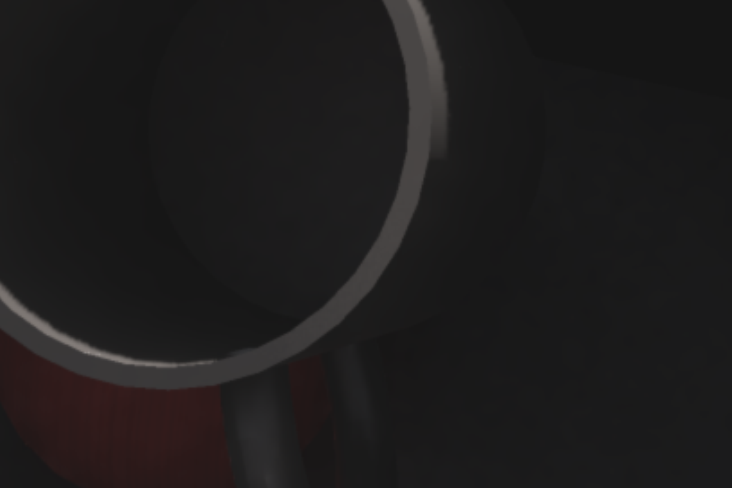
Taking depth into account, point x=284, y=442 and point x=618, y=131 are 19.5 centimeters apart.
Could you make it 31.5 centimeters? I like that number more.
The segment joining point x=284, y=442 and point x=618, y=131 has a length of 19.5 centimeters.
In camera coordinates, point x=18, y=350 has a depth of 43.9 centimeters.
